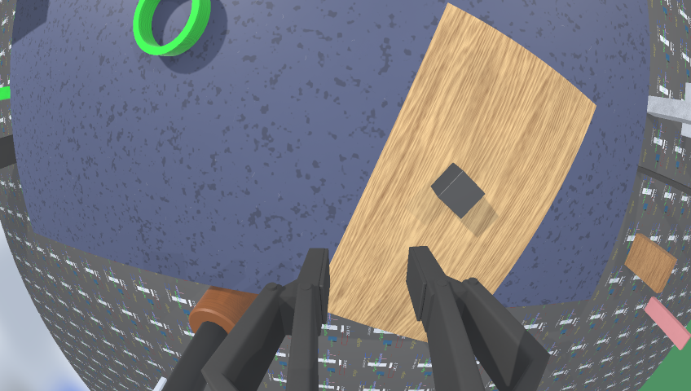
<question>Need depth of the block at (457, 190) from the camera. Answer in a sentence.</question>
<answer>It's about 251 mm away.</answer>
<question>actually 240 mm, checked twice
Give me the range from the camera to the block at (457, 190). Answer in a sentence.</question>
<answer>It's 240 mm away.</answer>
